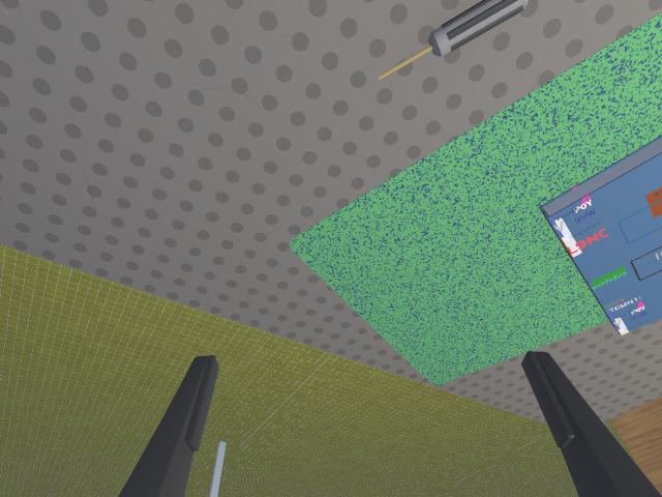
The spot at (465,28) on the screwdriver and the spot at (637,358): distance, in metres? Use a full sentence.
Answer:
A string stretched from the spot at (465,28) on the screwdriver to the spot at (637,358) would measure 0.53 m.
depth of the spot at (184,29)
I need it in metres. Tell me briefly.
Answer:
The spot at (184,29) is at a depth of 0.253 m.
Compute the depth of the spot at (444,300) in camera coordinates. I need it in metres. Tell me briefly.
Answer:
The camera depth at the spot at (444,300) is 0.435 m.
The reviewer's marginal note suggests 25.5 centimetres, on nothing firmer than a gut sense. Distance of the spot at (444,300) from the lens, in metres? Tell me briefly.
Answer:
The depth of the spot at (444,300) is 0.435 m.
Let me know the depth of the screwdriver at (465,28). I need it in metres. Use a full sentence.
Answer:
The distance between the lens and the screwdriver at (465,28) is 0.244 m.
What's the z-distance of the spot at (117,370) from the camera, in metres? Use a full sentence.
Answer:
The range from the camera to the spot at (117,370) is 1.92 m.
